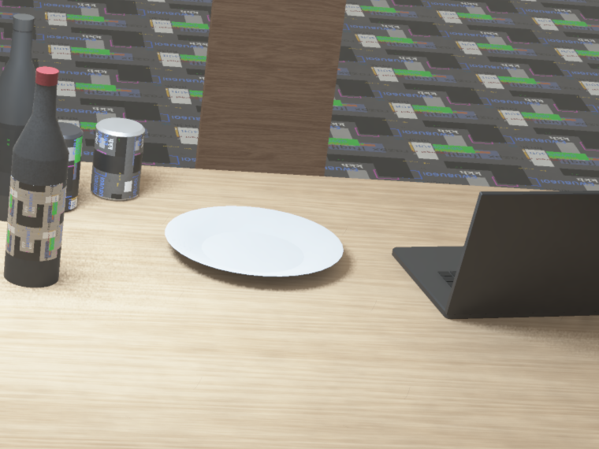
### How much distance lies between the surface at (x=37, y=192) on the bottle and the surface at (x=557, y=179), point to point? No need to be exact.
320 centimetres

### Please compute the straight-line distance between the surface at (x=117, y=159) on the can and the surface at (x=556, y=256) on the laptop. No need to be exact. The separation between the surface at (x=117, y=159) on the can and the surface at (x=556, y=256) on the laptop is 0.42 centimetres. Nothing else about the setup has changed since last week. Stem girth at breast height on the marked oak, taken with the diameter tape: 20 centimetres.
About 69 centimetres, going by the photo. Is 0.42 centimetres a typo?

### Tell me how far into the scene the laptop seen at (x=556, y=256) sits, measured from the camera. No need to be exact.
320 centimetres

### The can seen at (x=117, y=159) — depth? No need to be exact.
346 centimetres

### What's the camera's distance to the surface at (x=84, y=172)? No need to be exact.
359 centimetres

